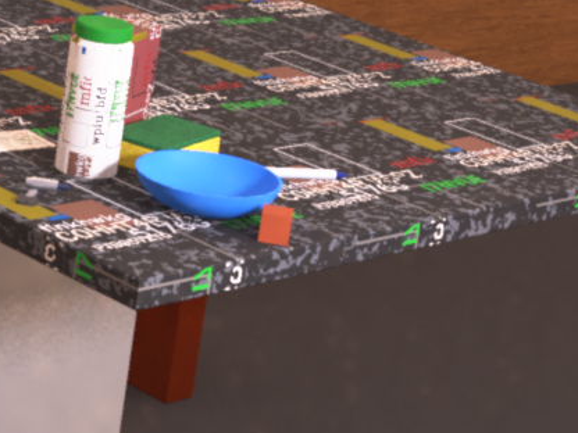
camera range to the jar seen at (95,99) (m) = 2.03
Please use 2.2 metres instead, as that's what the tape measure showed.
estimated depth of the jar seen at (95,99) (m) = 2.2
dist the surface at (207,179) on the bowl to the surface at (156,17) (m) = 0.77
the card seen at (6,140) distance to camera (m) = 2.33
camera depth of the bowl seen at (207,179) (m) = 2.26
